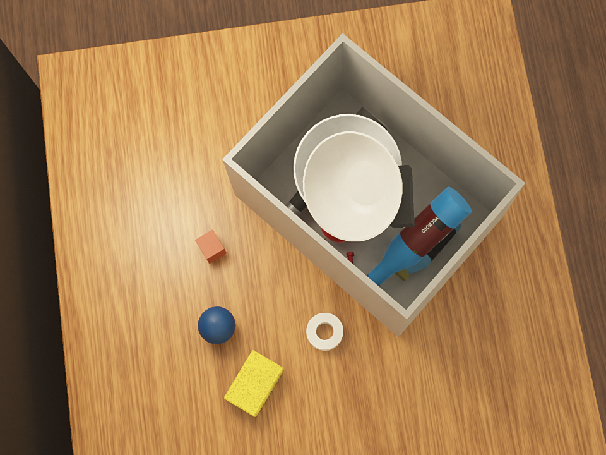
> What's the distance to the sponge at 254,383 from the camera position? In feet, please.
The depth is 6 ft.
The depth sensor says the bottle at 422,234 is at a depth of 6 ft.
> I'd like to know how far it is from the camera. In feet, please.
The depth is 6 ft.
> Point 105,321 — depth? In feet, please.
6 ft from the camera.
